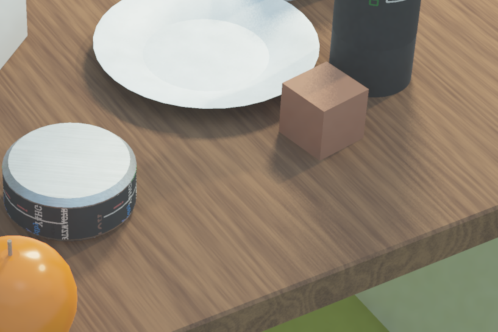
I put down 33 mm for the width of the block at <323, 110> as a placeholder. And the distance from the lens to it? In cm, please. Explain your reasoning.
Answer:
Actual size: about 6.9 cm
Edges: (282, 83), (362, 137)
Size in the image = sqrt((362 - 282)^2 + (137 - 83)^2) = 97 px
Focal length: about 1650 px
Depth = focal length * actual size / size in the image = 1650 * 6.9 / 97 = 117.4 cm
